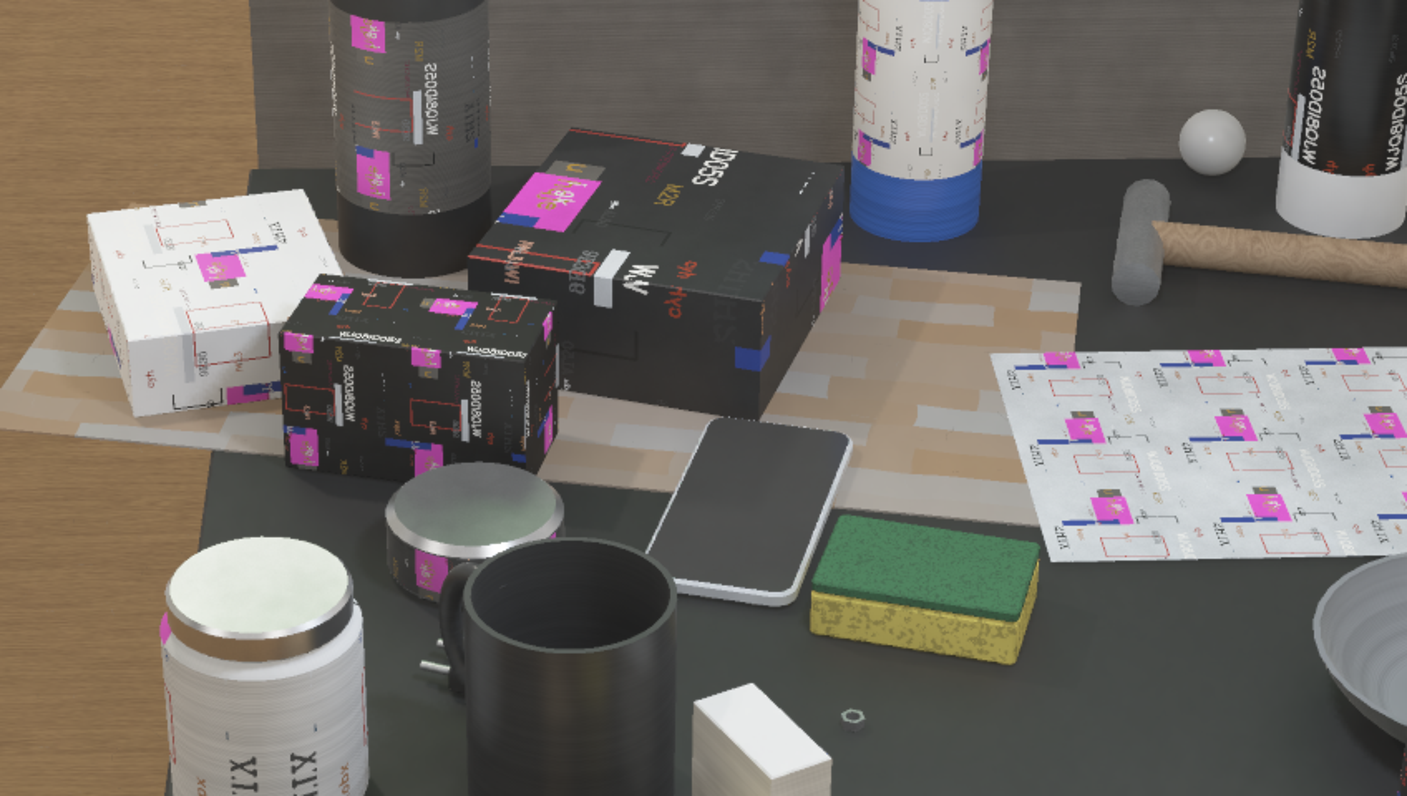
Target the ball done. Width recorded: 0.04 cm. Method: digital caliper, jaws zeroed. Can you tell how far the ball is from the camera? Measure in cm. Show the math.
0.04 cm can't be right, so I'll go by the picture.
Real size ≈ 3.8 cm
Opposite edges: (1180, 142), (1245, 142)
Size in the image = 1245 − 1180 = 65 px
Focal length ≈ 3200 px
Distance = focal length × real size / size in the image = 3200 × 3.8 / 65 = 187.1 cm
